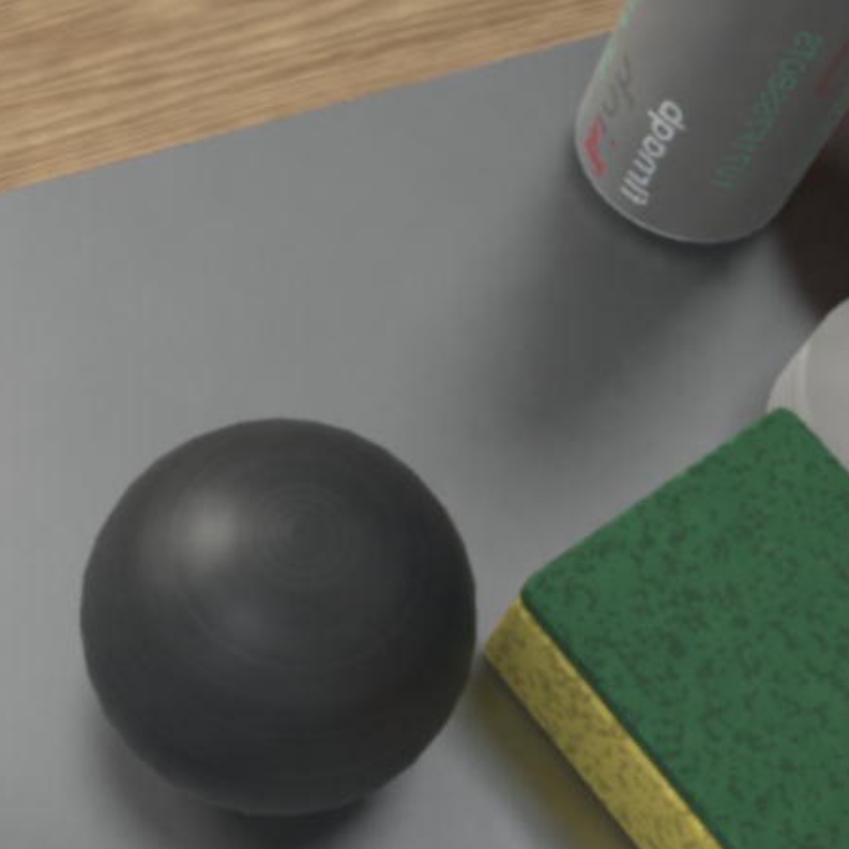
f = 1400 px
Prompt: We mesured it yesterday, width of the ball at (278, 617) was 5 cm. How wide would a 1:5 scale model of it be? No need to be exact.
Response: 1 cm

